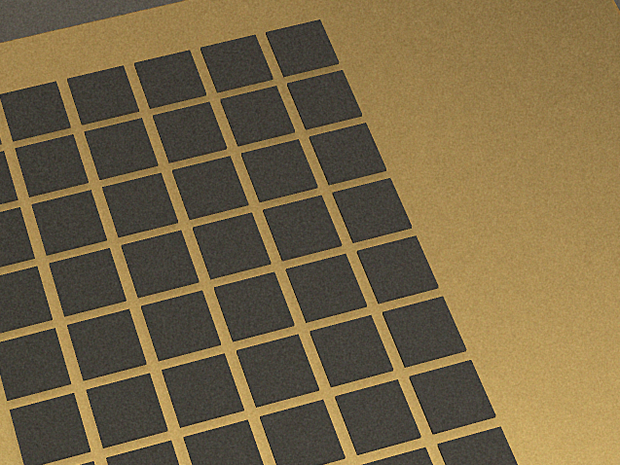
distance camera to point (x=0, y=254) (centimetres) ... 42.3
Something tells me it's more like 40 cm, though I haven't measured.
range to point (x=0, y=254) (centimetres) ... 42.3
